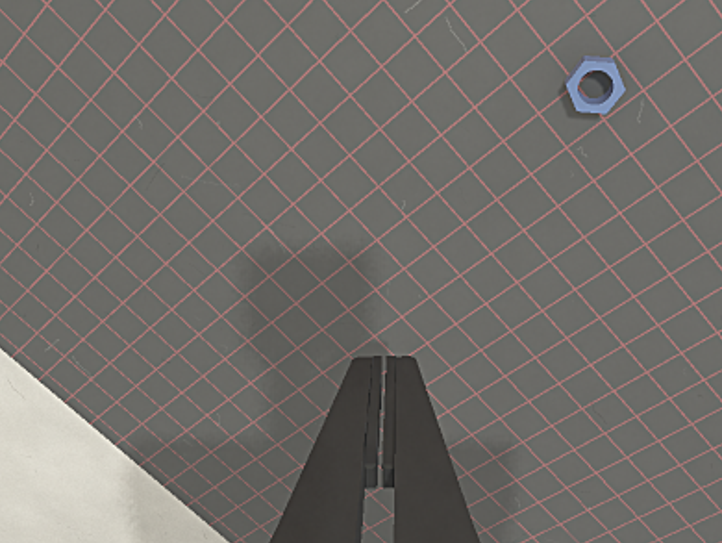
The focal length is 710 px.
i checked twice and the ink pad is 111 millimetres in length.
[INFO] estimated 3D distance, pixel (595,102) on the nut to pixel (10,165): 179 millimetres
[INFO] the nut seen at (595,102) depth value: 178 millimetres
